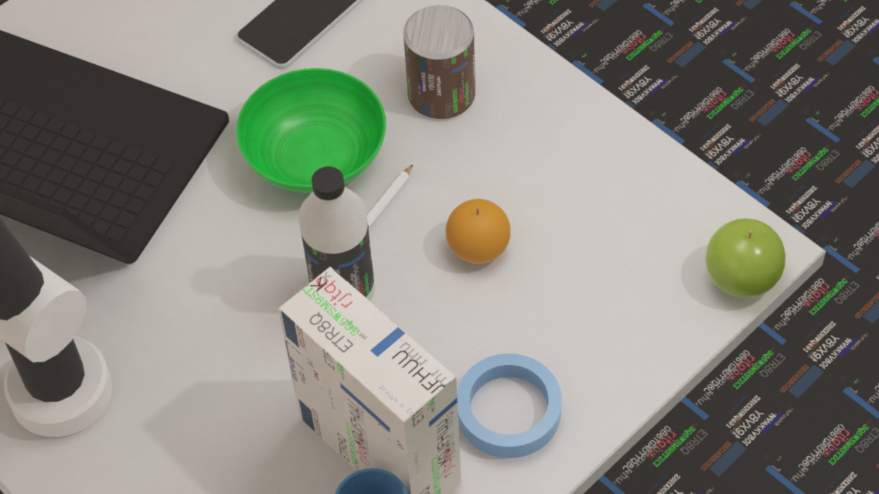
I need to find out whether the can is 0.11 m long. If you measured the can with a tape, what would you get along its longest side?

0.12 m

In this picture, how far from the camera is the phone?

2 m

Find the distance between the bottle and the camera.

1.67 m

